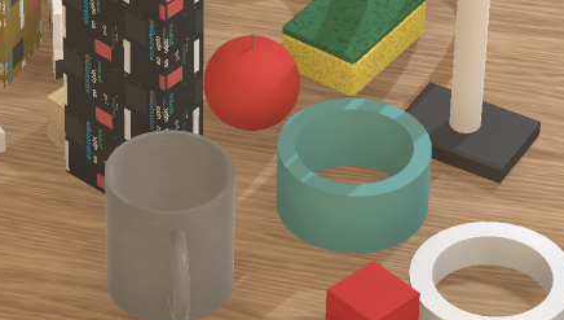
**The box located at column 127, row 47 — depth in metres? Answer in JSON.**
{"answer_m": 2.18}

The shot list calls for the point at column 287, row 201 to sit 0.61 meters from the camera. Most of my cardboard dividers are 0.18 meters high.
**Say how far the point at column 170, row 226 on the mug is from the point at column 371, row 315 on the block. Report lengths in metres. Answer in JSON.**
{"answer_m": 0.13}

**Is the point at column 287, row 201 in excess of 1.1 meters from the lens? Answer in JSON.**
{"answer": true}

